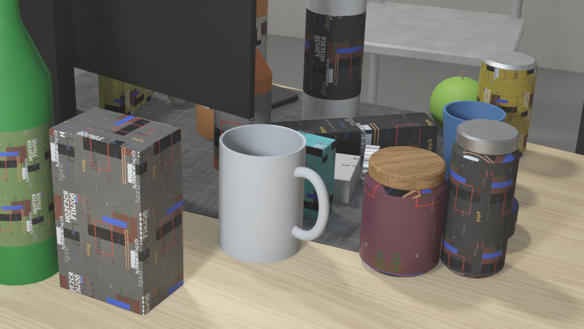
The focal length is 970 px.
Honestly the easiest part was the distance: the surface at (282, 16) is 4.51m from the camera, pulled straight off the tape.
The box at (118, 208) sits 0.919m from the camera.
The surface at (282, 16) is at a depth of 4.51m.
